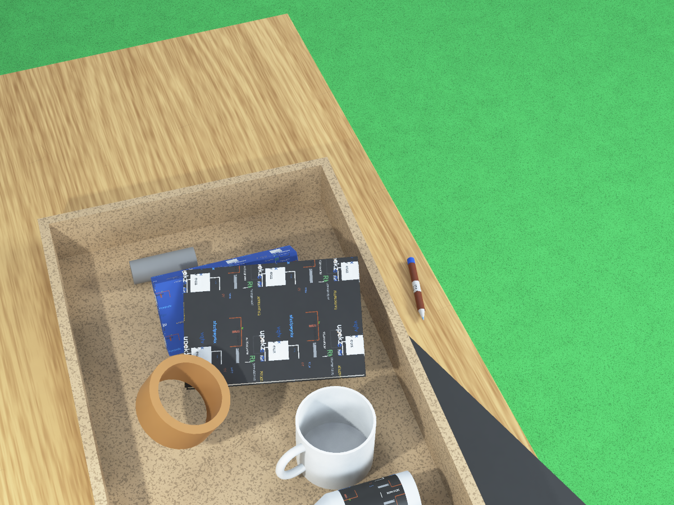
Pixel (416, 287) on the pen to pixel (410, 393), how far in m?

0.18 m

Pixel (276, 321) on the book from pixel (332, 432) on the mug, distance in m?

0.15 m

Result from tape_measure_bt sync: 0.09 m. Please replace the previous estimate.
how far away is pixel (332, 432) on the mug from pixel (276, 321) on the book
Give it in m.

0.09 m

